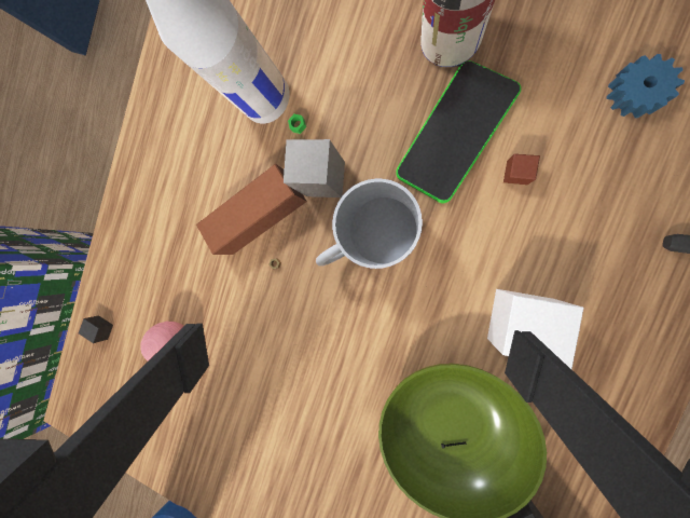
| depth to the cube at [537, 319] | 26.2 centimetres |
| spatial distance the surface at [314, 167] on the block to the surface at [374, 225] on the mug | 10 centimetres |
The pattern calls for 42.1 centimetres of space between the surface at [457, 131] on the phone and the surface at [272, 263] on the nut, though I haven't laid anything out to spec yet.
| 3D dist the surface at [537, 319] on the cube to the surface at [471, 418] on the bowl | 14.2 centimetres |
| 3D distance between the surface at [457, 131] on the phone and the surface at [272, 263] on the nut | 27.2 centimetres |
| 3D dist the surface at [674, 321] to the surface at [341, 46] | 47 centimetres |
